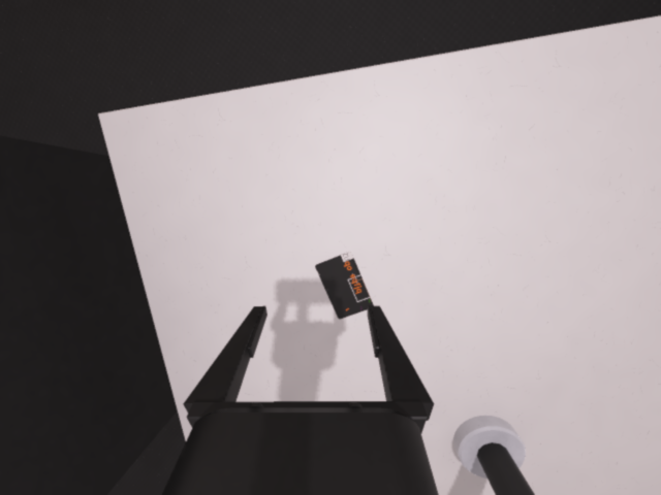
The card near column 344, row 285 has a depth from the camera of 32.3 centimeters.
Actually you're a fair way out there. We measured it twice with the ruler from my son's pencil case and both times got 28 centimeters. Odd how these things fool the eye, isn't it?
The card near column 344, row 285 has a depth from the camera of 28 centimeters.
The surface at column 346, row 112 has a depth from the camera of 24.5 centimeters.
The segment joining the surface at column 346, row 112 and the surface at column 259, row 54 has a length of 90.7 centimeters.
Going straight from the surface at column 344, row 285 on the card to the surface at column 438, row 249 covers 11.4 centimeters.
